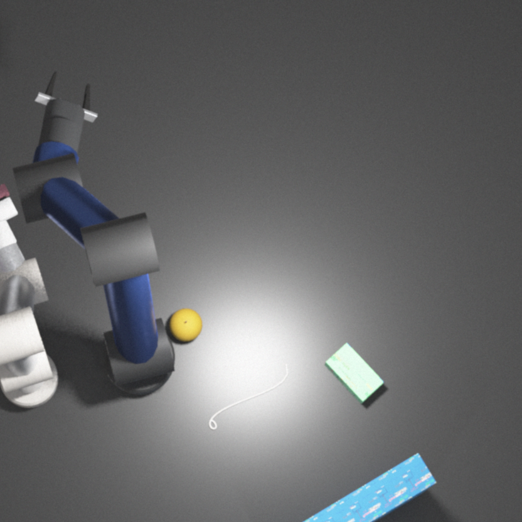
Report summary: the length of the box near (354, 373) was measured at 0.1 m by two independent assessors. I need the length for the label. The longest visible dimension of the box near (354, 373) is 0.1 m.
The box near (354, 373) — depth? The distance from the camera to the box near (354, 373) is 3.88 m.
